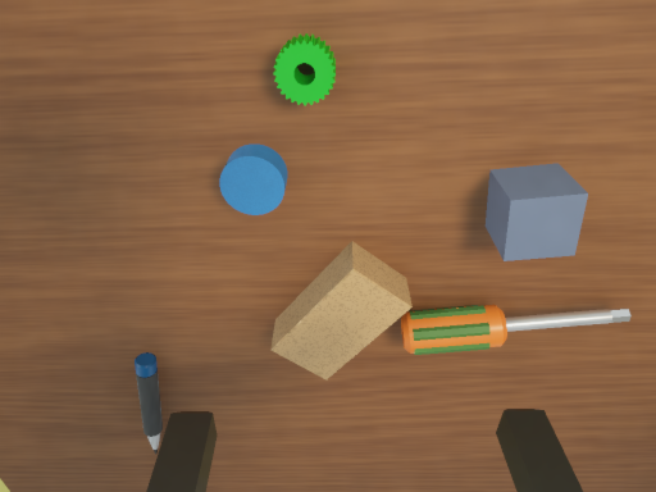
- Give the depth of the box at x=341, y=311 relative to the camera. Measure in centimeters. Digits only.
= 23.6
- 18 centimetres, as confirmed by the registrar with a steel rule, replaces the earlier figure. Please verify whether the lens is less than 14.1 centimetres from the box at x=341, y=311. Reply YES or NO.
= NO
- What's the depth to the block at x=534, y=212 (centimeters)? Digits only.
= 14.9
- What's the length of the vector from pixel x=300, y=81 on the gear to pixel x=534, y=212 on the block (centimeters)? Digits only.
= 8.6
